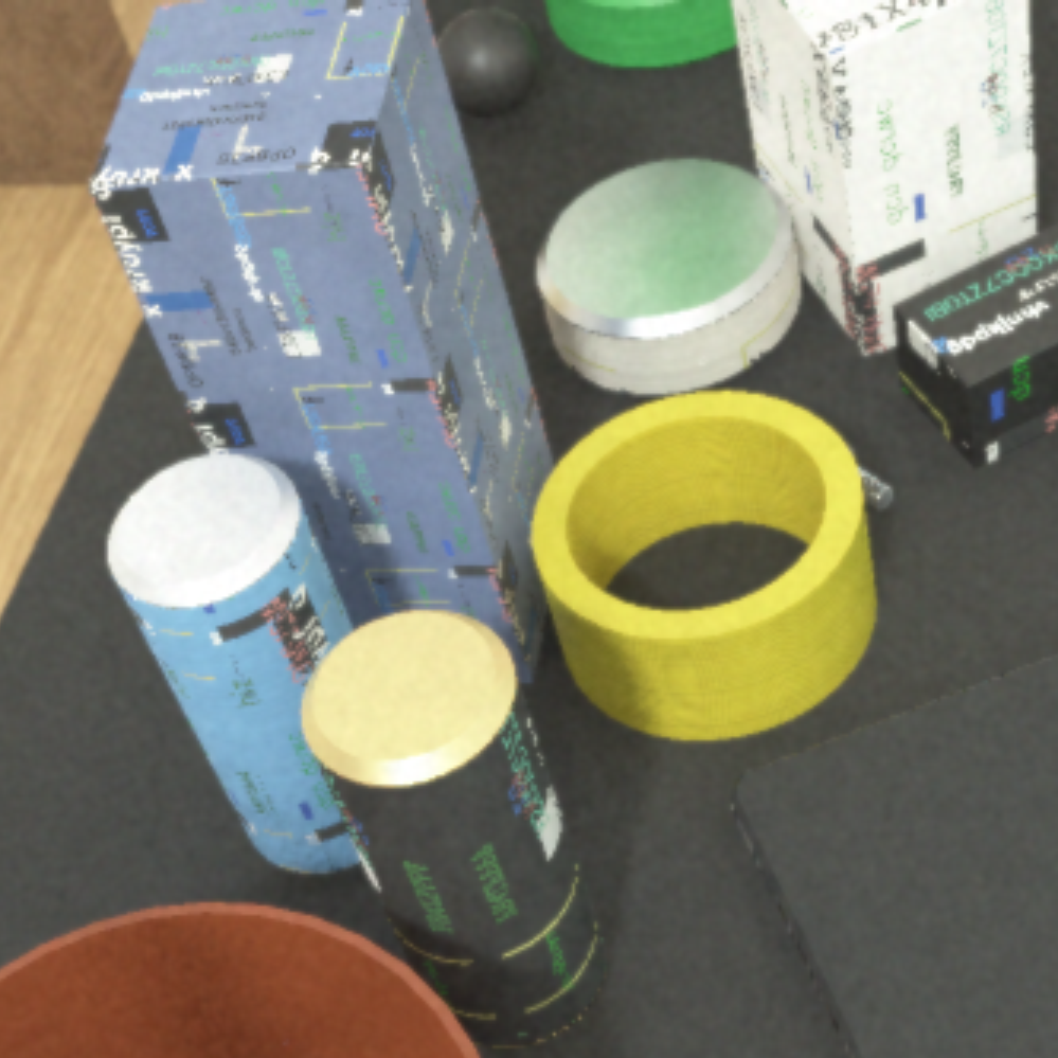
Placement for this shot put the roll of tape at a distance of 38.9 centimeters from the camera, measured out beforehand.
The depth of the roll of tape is 38.9 centimeters.
